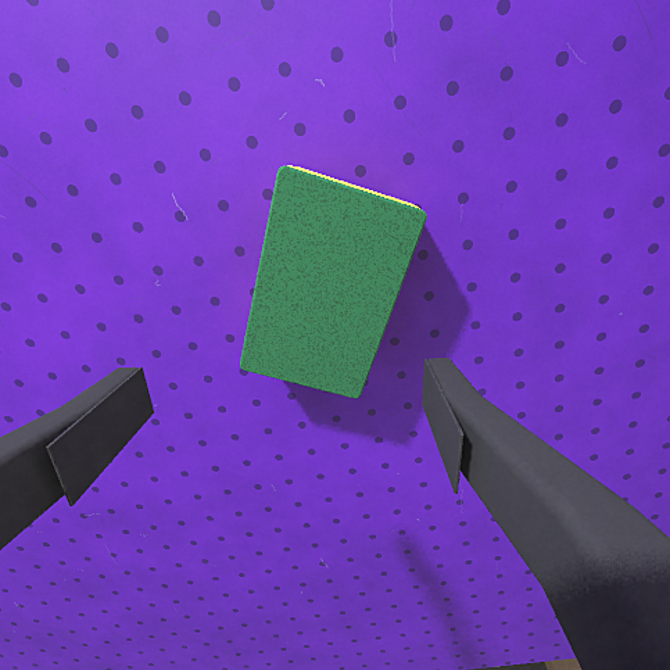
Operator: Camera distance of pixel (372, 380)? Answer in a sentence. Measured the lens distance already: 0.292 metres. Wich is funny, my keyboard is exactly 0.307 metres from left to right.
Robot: Pixel (372, 380) has a depth from the camera of 0.292 metres.
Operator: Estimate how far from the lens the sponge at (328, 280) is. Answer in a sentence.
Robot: The depth of the sponge at (328, 280) is 0.215 metres.
